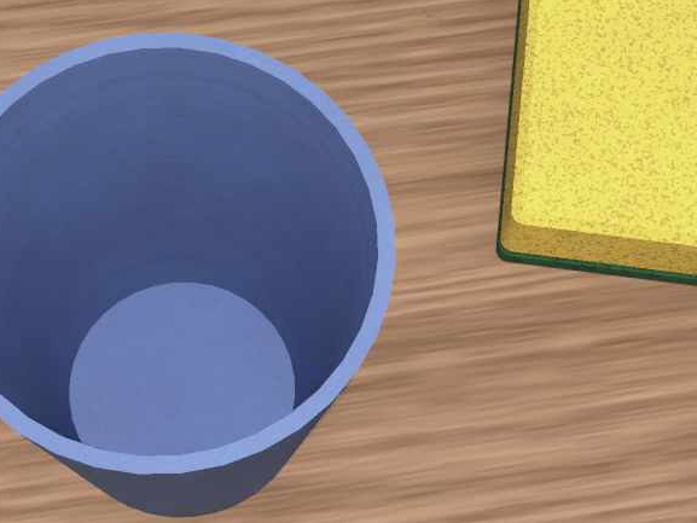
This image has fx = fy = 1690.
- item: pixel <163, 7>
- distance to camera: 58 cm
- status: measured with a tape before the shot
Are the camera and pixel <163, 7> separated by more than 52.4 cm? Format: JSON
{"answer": true}
